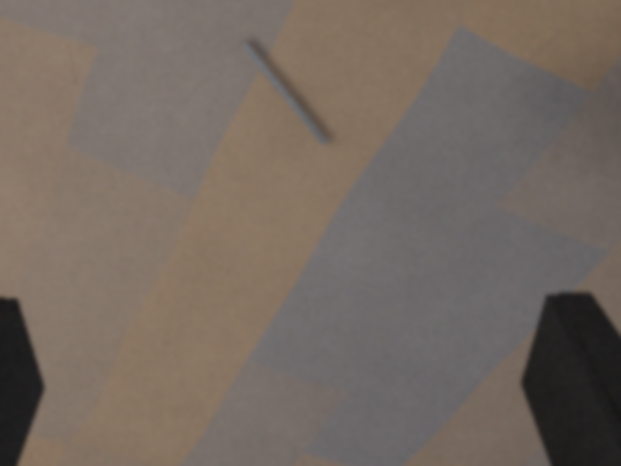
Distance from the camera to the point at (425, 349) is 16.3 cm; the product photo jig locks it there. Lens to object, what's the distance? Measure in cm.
16.3 cm

